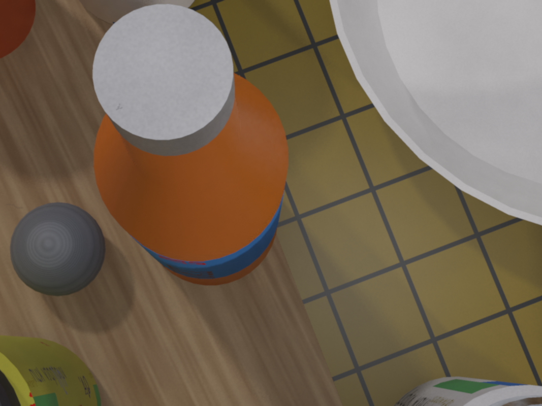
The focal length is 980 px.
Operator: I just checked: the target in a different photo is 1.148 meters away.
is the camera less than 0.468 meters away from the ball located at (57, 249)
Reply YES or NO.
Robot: YES
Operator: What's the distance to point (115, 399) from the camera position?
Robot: 0.424 meters
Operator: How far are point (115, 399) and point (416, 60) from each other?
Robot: 0.202 meters
